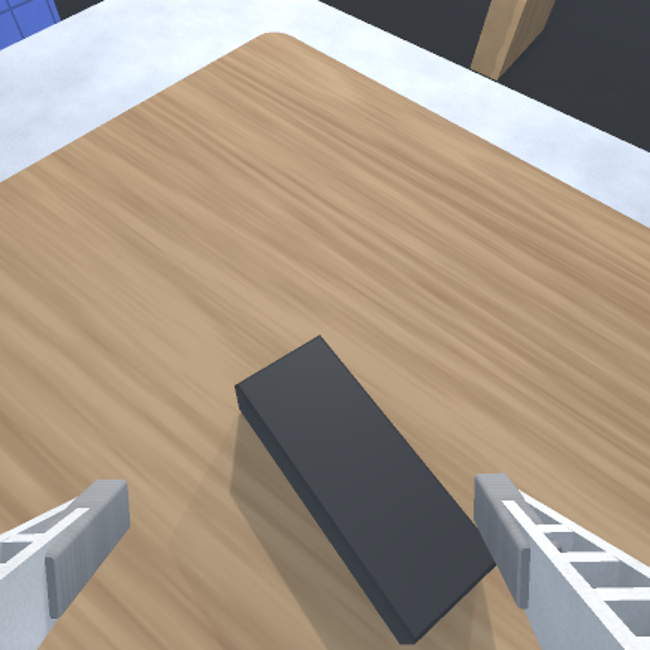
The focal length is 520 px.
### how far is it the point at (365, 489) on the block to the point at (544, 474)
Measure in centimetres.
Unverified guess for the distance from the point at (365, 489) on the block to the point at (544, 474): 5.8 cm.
~7.1 cm

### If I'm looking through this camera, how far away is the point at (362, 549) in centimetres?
~14.1 cm

